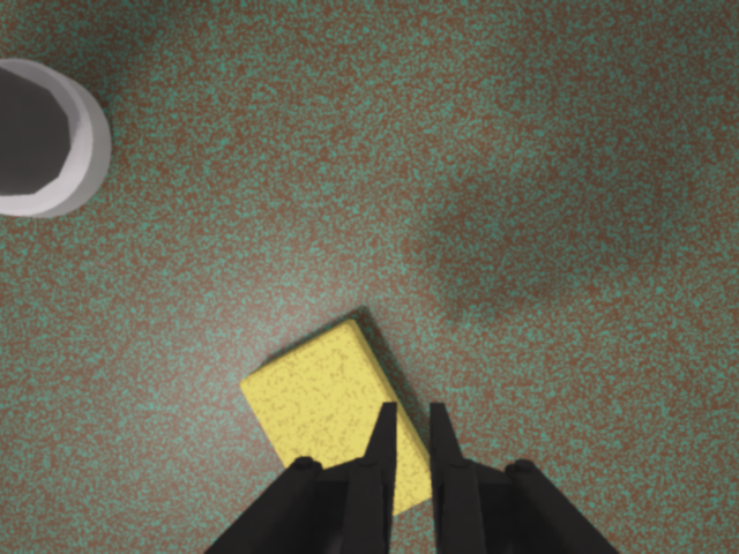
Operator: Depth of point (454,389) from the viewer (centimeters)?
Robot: Around 28.7 centimetres
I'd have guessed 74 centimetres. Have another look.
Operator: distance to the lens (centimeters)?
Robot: Around 28.7 centimetres
